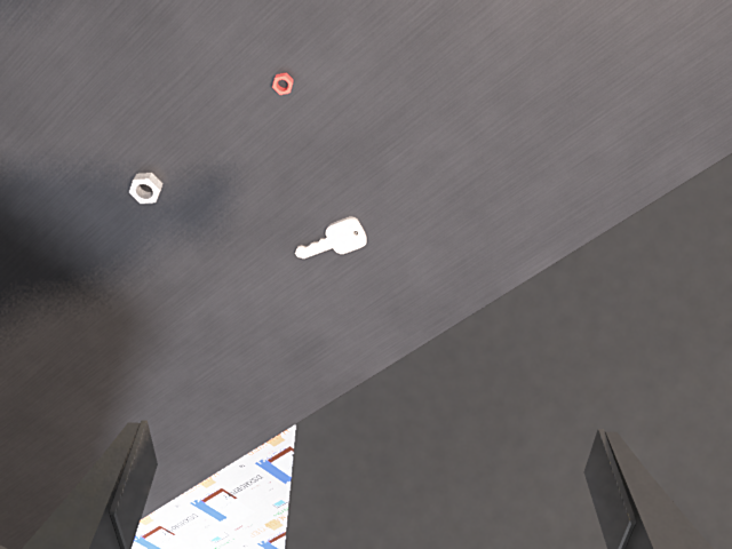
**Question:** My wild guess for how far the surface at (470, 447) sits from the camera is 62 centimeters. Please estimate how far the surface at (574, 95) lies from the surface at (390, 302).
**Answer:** 17.9 centimeters

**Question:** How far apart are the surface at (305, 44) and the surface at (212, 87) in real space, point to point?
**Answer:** 5.9 centimeters

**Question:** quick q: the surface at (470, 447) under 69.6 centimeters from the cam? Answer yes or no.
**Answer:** No

